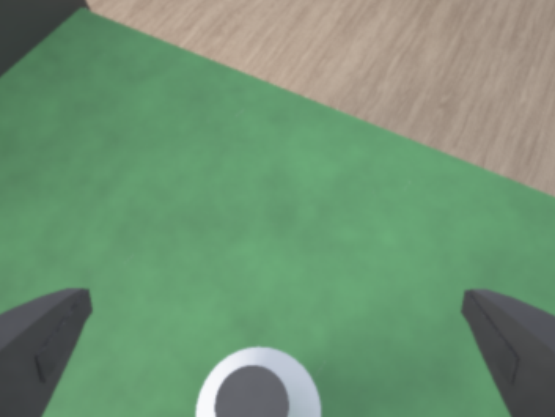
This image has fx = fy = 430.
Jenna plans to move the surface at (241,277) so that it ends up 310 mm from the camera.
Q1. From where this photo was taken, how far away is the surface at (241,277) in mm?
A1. Along the camera's viewing axis, the surface at (241,277) is 382 mm out.

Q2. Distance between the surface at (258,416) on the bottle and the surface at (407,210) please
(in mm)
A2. The vector from the surface at (258,416) on the bottle to the surface at (407,210) has a length of 284 mm.

